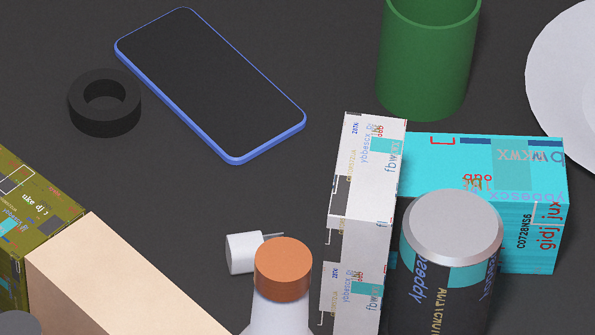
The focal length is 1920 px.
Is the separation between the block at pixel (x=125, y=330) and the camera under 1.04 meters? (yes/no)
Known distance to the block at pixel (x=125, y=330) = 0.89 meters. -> yes
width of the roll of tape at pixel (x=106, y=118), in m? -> 0.04 meters
